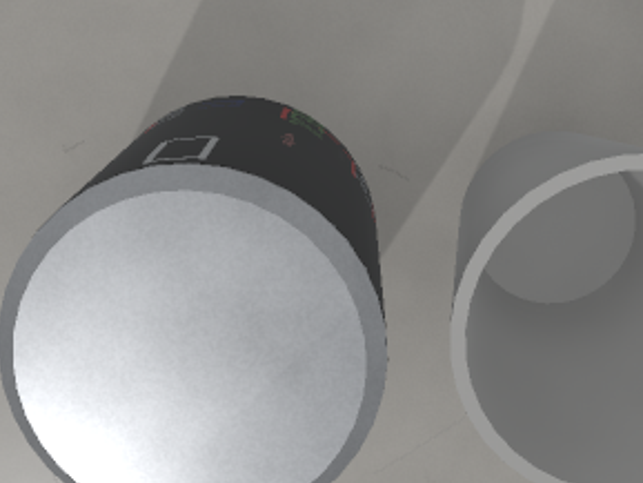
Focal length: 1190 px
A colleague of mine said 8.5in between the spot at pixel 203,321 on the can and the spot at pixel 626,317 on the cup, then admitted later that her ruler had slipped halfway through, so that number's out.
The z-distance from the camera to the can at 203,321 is 8.6in.
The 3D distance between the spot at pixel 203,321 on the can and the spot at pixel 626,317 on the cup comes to 5.2in.
